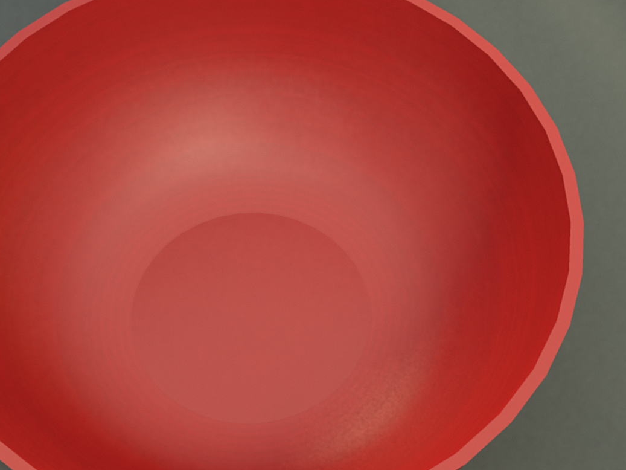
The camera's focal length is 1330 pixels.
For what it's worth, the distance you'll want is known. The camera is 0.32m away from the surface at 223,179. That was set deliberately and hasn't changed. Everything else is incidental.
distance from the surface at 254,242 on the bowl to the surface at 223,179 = 0.019m
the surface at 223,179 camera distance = 0.32m
